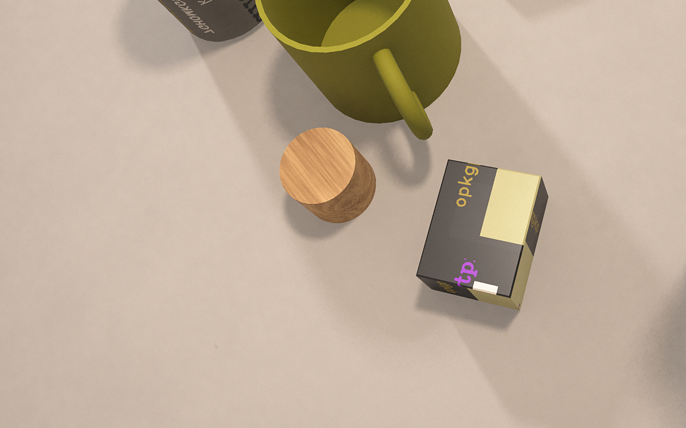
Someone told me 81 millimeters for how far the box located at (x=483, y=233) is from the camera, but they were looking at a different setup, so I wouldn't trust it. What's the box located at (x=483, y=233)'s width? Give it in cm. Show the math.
Depth ≈ 42.1 cm
Edge pixels: (431, 218), (536, 244)
Apparent size = √((536 - 431)² + (244 - 218)²) = 108 px
Focal length ≈ 830 px
Real size = depth · apparent size / focal length = 42.1 · 108 / 830 = 5.5 cm
